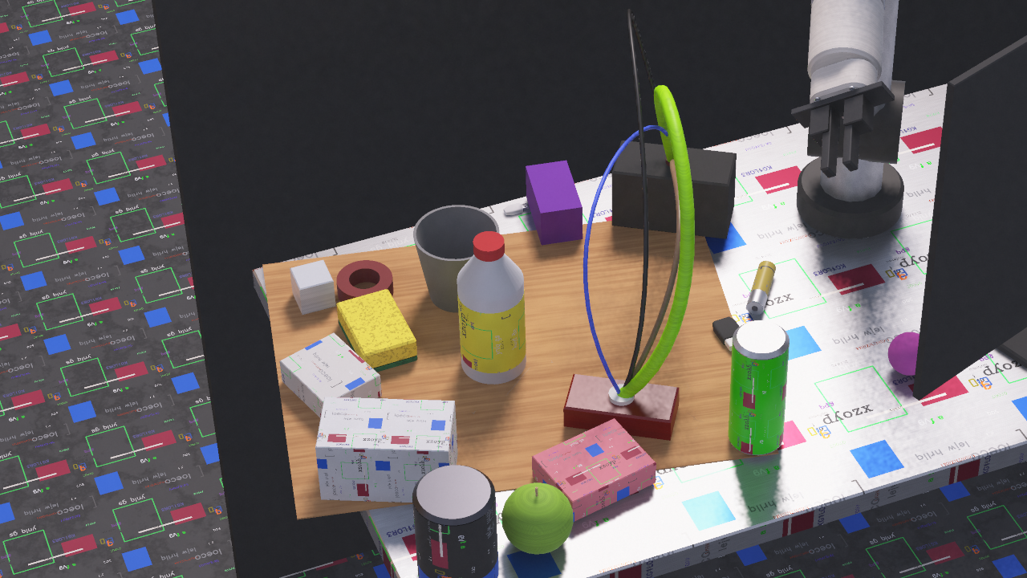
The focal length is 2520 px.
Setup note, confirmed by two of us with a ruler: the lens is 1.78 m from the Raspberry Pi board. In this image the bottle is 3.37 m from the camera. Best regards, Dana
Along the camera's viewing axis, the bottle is 3.37 m out.
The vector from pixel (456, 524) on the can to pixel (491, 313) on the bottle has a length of 0.4 m.
